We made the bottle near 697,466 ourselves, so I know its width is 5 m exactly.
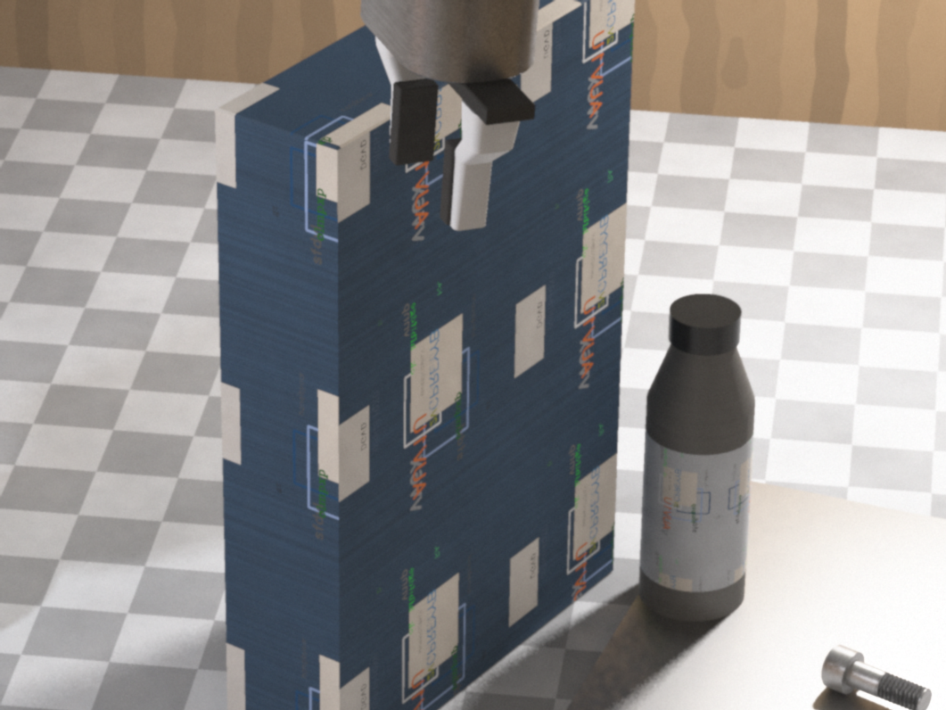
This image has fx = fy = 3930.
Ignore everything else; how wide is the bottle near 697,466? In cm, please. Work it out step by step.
5 m can't be right, so I'll go by the picture.
Distance from the camera ≈ 164.4 cm
Edges: (644, 454), (752, 460)
Apparent size = √((752 - 644)² + (460 - 454)²) = 108 px
Real size = distance from the camera · apparent size / focal length = 164.4 · 108 / 3930 = 4.5 cm
